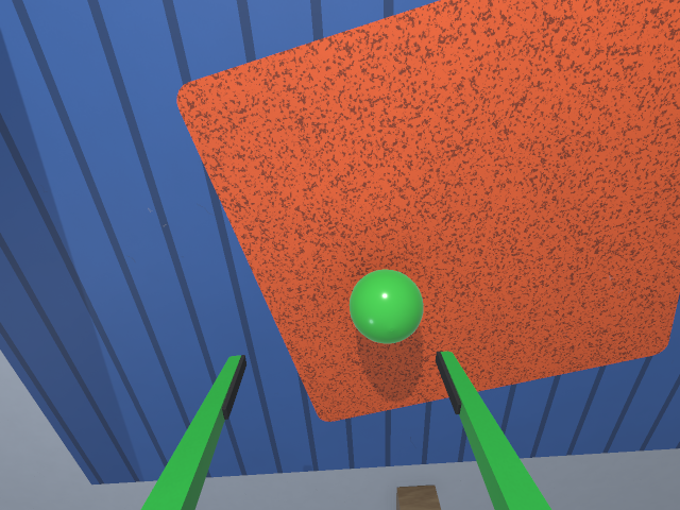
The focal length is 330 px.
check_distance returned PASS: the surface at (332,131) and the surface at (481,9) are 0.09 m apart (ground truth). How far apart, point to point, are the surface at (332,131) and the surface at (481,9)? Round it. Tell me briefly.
It's 0.09 m, as stated.
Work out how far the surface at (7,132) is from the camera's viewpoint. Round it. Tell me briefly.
It's 0.18 m away.
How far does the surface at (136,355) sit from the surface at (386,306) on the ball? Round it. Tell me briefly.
0.19 m
